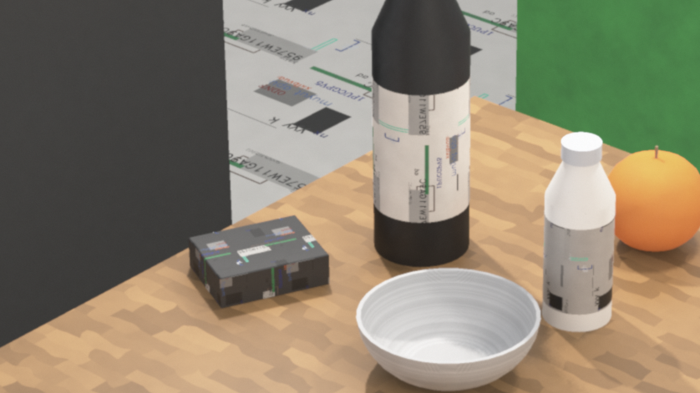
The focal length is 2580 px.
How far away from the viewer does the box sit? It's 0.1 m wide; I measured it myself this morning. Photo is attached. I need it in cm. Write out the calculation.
Real size ≈ 10.0 cm (given)
Edge pixels: (196, 274), (321, 247)
Size in the image = √((321 - 196)² + (274 - 247)²) = 128 px
Distance = focal length · real size / size in the image = 2580 · 10.0 / 128 = 201.6 cm
